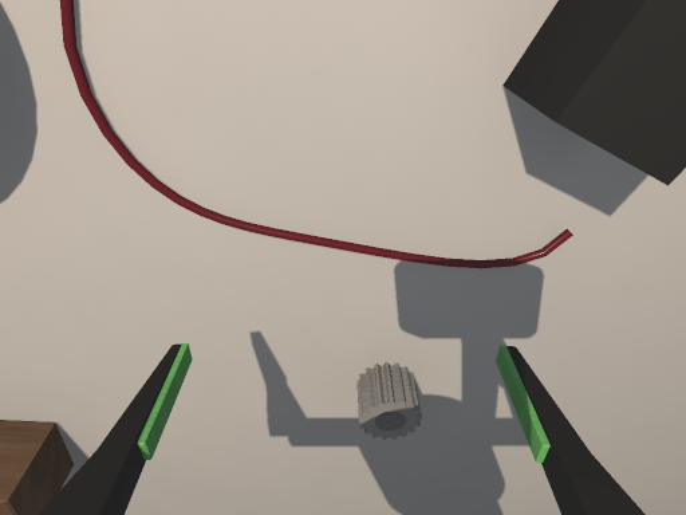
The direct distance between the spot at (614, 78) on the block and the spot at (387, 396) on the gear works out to 0.139 m.
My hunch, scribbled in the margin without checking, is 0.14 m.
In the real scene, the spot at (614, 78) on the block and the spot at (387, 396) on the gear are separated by 0.139 m, point to point.
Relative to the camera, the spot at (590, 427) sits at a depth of 0.228 m.
